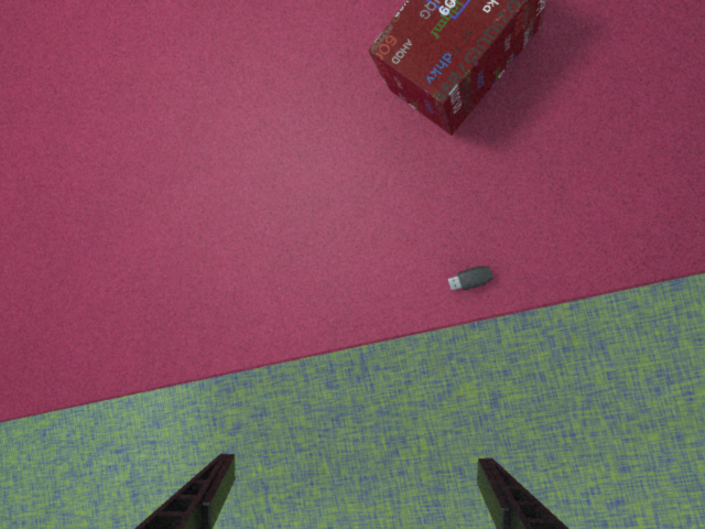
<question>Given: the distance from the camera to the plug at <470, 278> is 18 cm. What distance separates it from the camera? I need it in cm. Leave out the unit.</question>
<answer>18</answer>
